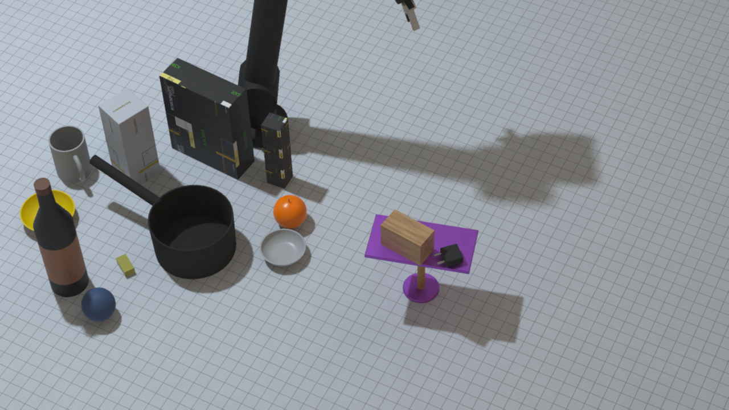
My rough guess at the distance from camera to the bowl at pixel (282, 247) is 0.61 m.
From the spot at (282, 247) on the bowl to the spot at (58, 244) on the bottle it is 0.46 m.
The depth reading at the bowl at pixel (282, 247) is 3.02 m.
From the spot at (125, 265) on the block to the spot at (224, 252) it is 0.2 m.
